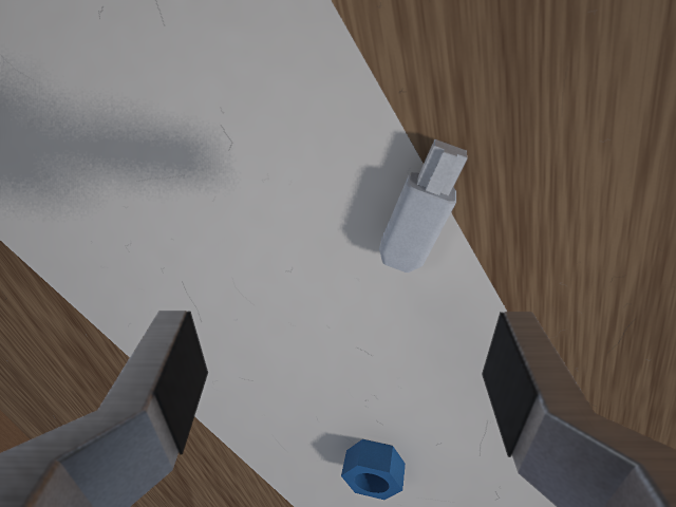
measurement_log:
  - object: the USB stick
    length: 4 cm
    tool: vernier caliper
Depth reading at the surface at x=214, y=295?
21.8 cm

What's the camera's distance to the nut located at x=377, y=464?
24.8 cm

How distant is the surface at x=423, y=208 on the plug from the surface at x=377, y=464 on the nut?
16.9 cm

